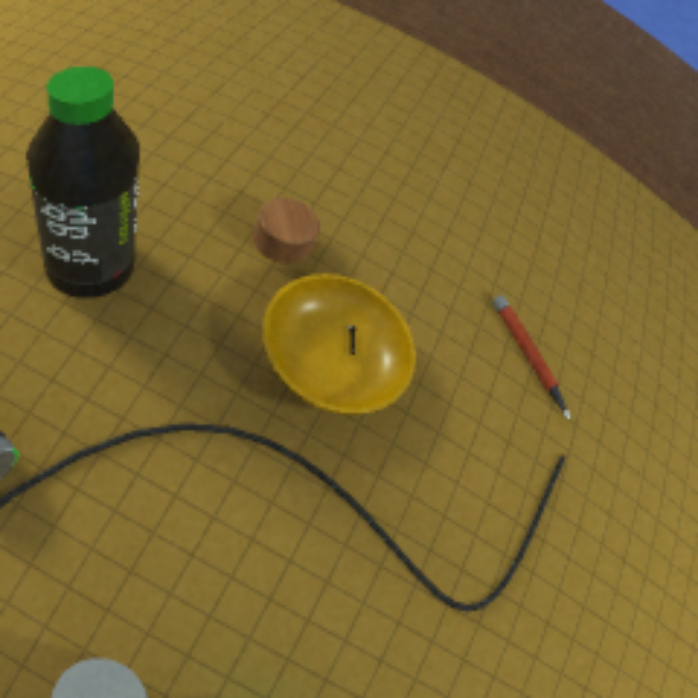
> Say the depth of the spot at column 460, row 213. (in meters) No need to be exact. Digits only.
0.5
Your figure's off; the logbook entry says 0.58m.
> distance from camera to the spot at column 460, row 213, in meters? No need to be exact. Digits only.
0.58
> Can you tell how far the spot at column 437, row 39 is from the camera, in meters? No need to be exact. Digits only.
2.93
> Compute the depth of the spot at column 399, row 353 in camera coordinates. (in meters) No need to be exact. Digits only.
0.45
